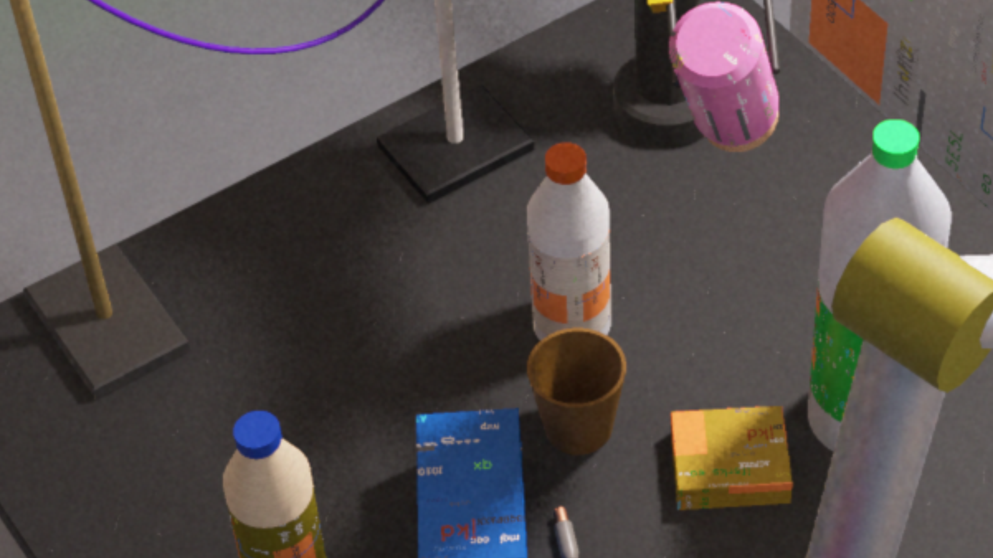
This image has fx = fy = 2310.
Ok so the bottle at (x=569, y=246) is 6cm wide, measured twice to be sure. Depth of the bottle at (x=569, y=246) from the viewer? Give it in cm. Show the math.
True size ≈ 6.0 cm (given)
Endpoints: (530, 242), (609, 237)
Size in pixels = √((609 − 530)² + (242 − 237)²) = 79 px
Distance from the camera = focal length × true size / size in pixels = 2310 × 6.0 / 79 = 175.4 cm
